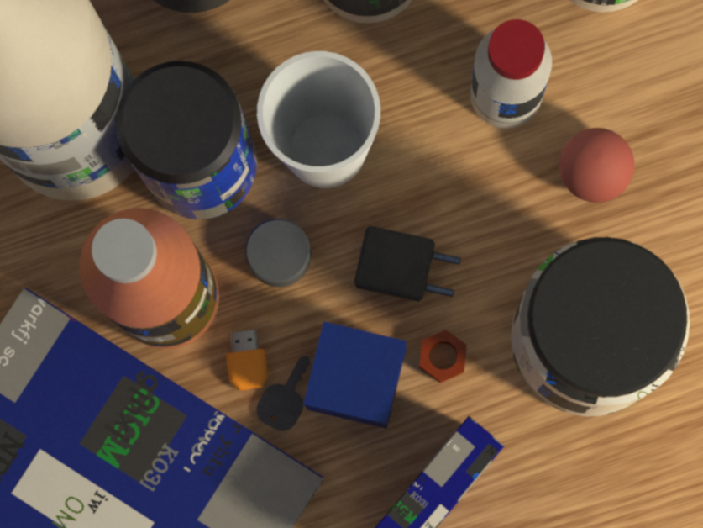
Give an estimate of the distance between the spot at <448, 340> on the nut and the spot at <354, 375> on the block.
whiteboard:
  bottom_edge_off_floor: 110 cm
Roughly 6.6 cm.

